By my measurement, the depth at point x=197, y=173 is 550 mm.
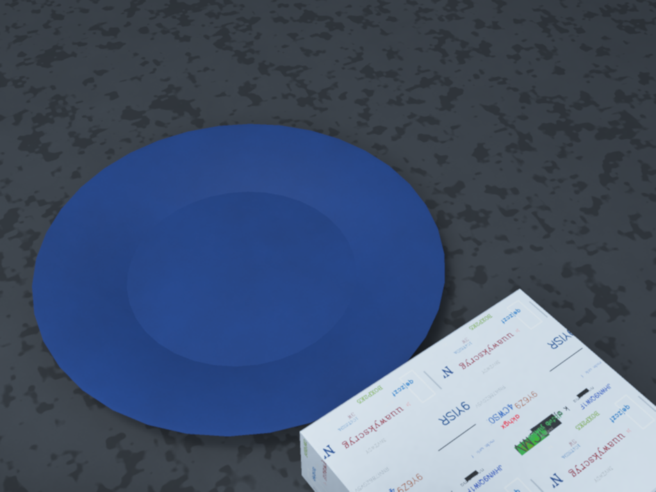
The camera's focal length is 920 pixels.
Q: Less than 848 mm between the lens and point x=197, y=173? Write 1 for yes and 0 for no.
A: 1
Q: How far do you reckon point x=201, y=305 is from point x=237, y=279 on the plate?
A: approx. 26 mm
